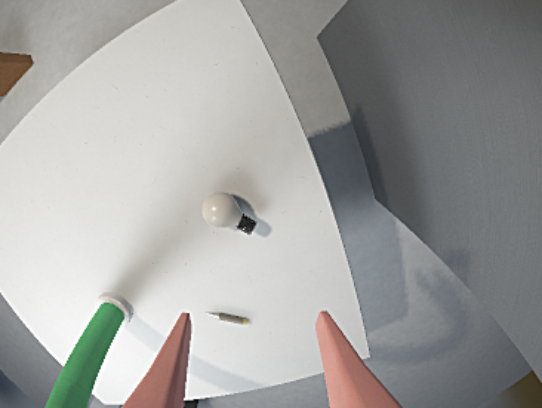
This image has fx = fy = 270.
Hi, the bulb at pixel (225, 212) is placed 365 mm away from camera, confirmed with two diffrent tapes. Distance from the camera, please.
365 mm

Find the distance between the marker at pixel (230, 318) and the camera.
Around 473 mm

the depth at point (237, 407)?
Around 1867 mm

